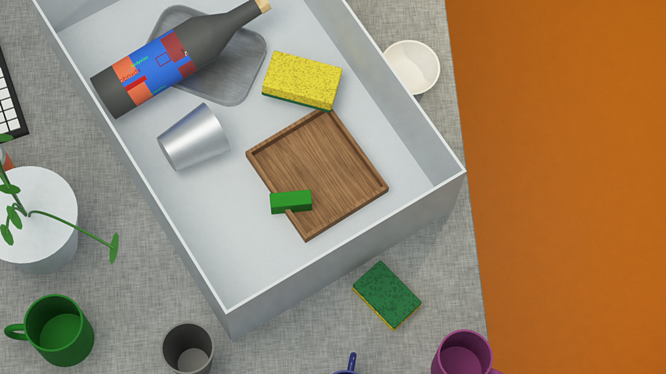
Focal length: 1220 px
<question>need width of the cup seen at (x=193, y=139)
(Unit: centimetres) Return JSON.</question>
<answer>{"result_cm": 10}</answer>
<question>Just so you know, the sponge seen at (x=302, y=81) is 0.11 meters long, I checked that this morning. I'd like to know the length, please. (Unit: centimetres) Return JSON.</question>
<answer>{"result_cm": 11}</answer>
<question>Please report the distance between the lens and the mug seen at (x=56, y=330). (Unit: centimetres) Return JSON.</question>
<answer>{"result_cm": 176}</answer>
